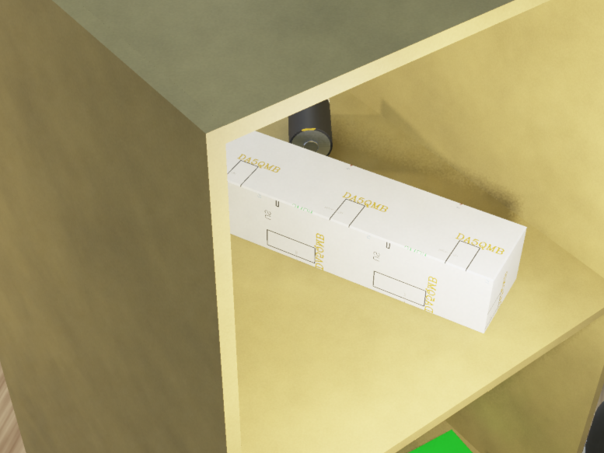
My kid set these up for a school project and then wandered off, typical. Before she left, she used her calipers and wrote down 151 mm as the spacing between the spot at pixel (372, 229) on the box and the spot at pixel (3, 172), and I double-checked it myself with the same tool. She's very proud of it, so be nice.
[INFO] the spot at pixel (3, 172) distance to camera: 410 mm.
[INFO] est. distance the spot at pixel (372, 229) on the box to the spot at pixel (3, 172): 151 mm.
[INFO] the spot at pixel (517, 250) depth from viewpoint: 454 mm.
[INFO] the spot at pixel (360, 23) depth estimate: 289 mm.
